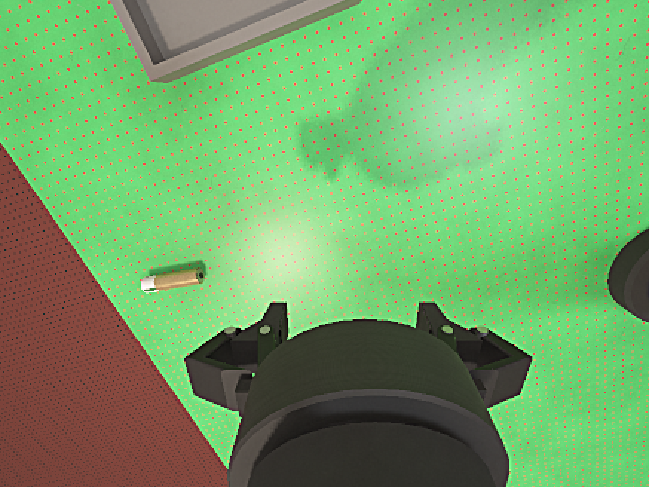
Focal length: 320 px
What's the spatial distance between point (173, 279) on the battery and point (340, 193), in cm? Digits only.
15.8
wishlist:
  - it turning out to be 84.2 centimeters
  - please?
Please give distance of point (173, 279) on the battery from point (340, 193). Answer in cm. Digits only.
15.8
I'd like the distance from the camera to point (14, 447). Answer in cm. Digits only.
192.7
